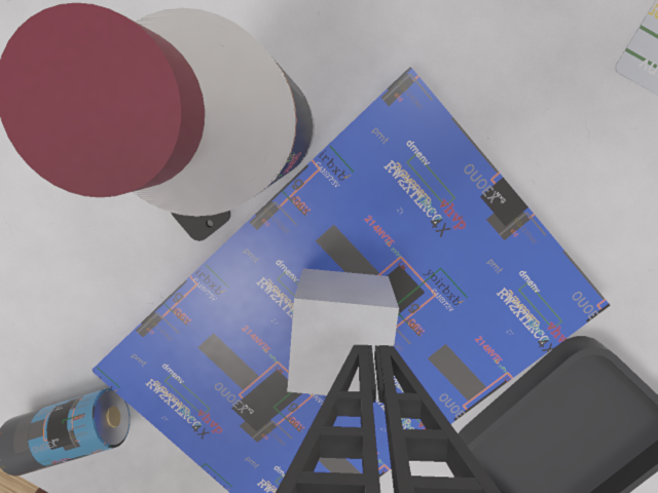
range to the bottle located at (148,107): 7 centimetres
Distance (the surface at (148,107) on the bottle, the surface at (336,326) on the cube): 14 centimetres
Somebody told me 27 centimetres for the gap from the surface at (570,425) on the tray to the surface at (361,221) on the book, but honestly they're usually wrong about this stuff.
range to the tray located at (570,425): 26 centimetres
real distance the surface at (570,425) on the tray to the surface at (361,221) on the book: 18 centimetres
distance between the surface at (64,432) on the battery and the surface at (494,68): 29 centimetres
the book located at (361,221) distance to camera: 23 centimetres
